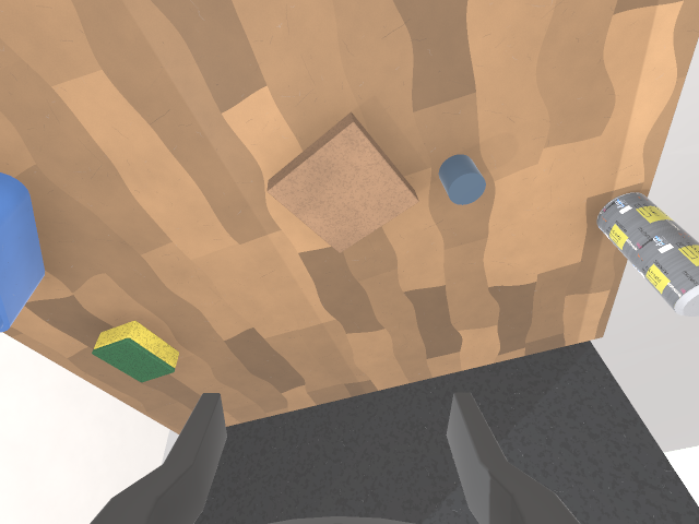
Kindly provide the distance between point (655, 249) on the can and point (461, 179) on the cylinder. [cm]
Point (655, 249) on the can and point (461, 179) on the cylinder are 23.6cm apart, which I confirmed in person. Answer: 23.6cm.
